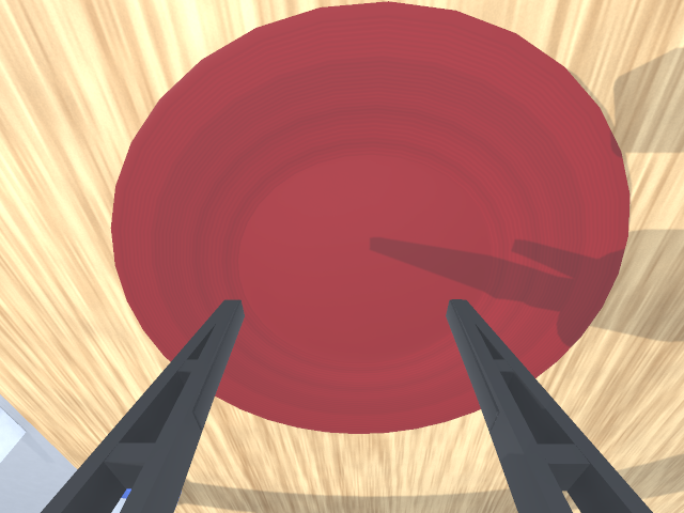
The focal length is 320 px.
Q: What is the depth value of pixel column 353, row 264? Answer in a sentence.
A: The z-distance from the camera to pixel column 353, row 264 is 0.166 m.
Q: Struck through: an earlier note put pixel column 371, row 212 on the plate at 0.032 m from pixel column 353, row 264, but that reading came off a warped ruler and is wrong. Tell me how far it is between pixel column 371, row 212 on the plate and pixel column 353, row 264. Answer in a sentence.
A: Between pixel column 371, row 212 on the plate and pixel column 353, row 264, the distance is 0.031 m.
